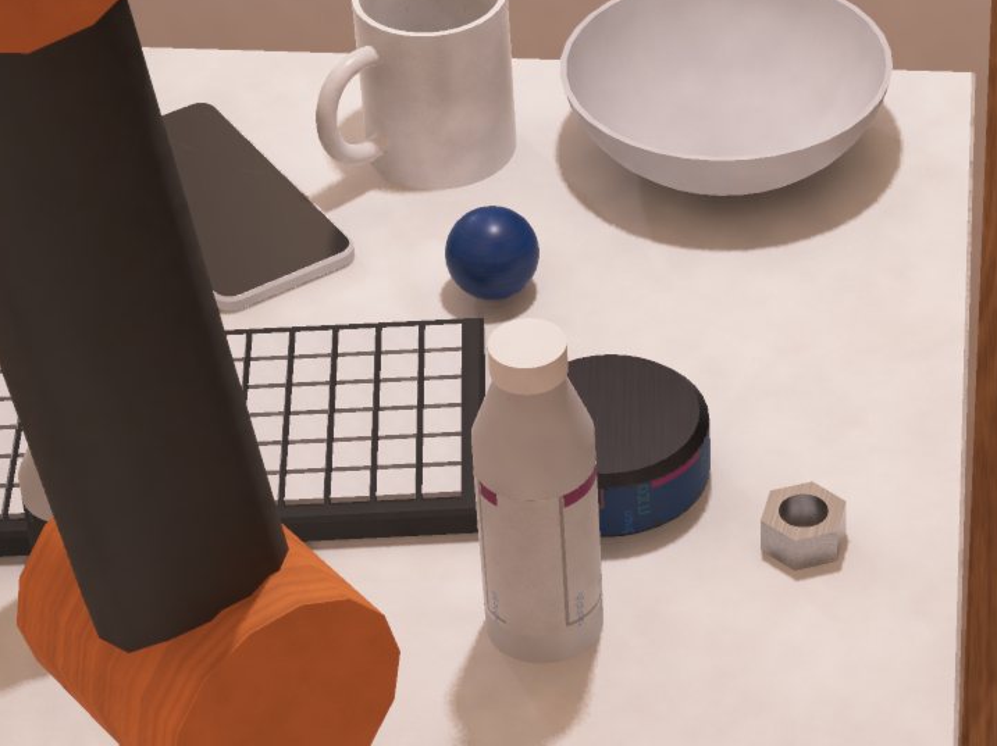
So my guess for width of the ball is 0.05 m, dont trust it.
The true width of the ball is 0.04 m.
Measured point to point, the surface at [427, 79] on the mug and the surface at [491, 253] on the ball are 0.1 m apart.
